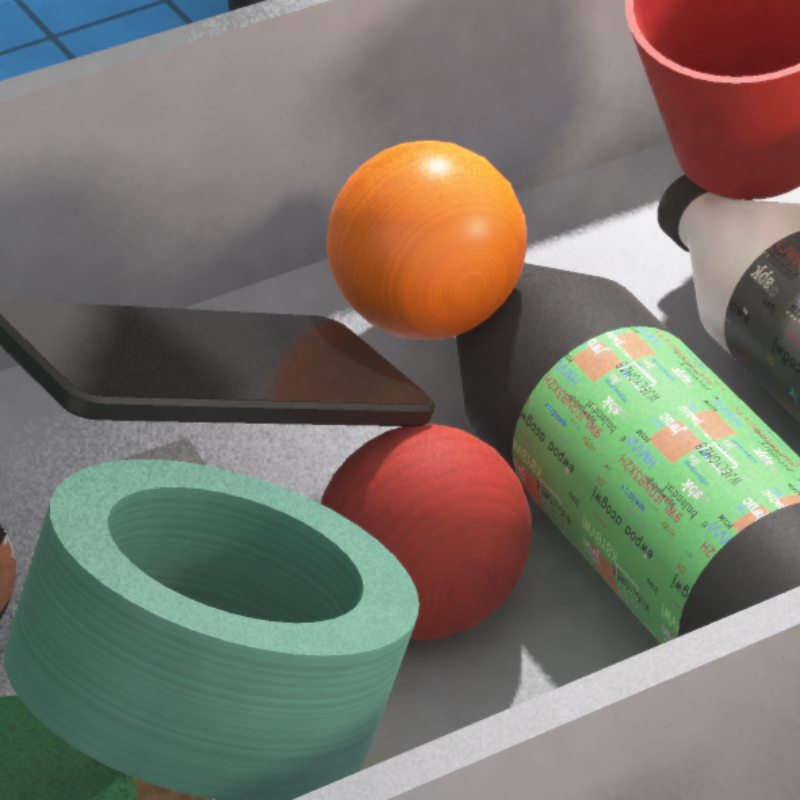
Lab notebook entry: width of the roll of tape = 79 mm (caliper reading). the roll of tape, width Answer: 79 mm
